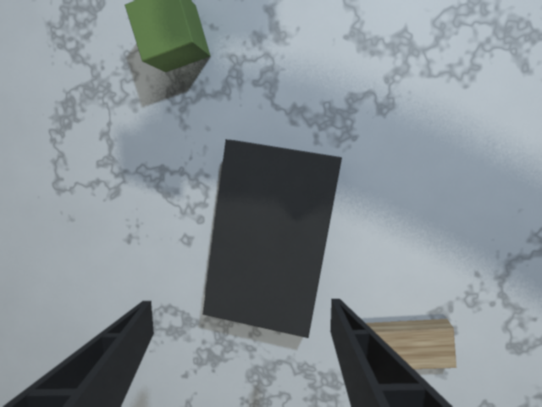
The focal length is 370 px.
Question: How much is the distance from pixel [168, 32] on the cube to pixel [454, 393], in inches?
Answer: Around 13.8 inches, point to point.

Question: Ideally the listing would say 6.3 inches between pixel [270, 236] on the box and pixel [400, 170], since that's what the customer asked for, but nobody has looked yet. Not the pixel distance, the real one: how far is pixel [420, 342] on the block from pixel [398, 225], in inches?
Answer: It's about 3.5 inches.

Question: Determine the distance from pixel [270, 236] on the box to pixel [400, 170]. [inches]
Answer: Roughly 4.4 inches.

